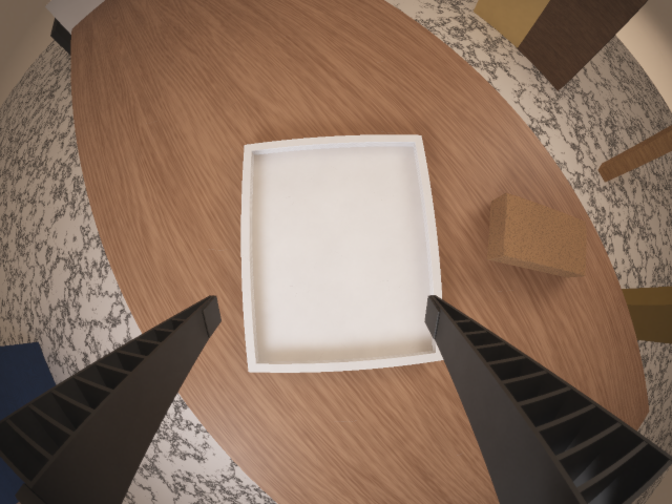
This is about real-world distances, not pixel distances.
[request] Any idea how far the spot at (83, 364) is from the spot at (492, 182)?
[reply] Approximately 1.853 m
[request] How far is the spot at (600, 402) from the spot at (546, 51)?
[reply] Approximately 1.89 m
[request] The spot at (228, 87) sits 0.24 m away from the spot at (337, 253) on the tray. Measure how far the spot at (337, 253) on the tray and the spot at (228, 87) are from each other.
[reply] 0.24 m
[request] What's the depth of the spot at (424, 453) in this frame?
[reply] Approximately 0.225 m
